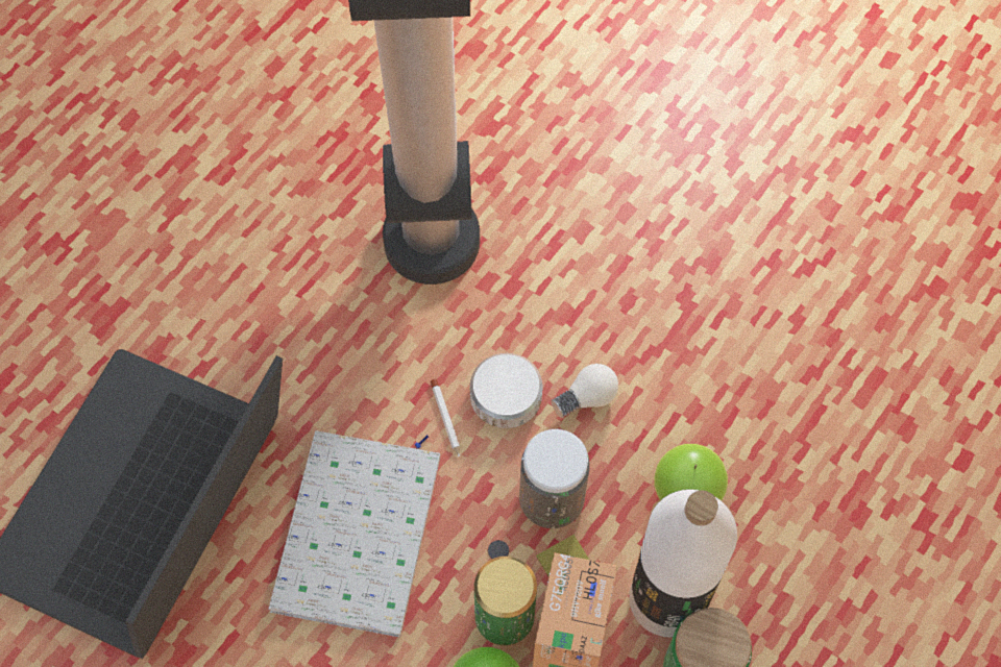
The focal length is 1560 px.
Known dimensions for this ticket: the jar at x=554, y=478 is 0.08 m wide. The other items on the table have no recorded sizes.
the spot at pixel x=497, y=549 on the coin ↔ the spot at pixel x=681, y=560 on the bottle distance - 0.35 m
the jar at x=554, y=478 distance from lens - 1.85 m
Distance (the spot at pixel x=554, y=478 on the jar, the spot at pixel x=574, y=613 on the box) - 0.18 m
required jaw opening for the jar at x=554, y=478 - 0.08 m
